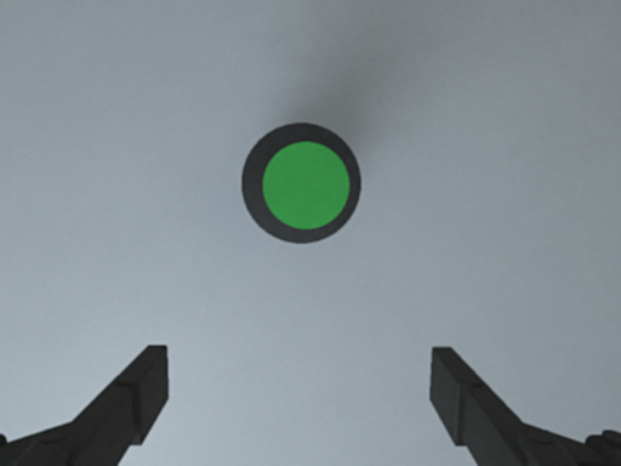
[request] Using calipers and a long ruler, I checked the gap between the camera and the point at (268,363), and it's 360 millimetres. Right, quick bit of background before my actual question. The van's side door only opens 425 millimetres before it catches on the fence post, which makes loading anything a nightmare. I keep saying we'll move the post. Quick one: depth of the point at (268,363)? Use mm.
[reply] 360 millimetres.
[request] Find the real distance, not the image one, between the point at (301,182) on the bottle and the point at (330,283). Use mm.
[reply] Approximately 178 millimetres.
